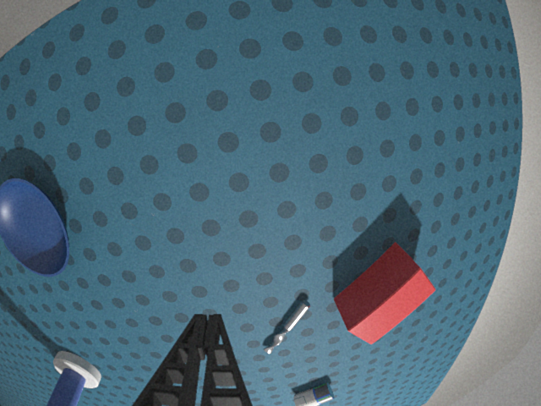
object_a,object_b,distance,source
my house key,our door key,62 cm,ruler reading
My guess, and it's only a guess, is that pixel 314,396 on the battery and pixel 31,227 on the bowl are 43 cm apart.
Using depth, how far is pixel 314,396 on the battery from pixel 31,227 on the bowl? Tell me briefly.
Straight line: 46.4 cm.
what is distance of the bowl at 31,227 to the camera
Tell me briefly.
19.1 cm, roughly.
